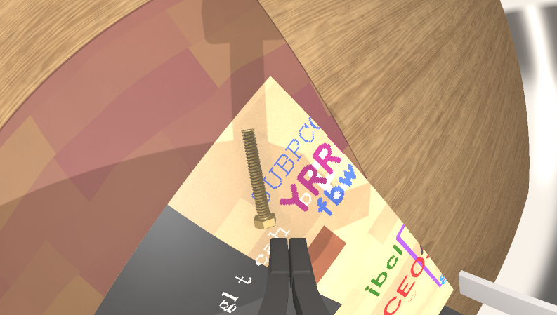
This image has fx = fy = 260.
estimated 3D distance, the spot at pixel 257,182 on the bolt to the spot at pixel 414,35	141.8 centimetres
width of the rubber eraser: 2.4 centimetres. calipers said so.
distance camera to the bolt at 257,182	10.8 centimetres
